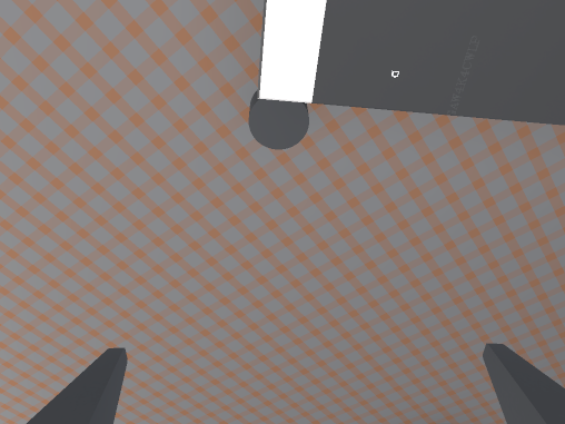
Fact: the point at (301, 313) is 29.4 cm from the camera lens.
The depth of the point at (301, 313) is 29.4 cm.
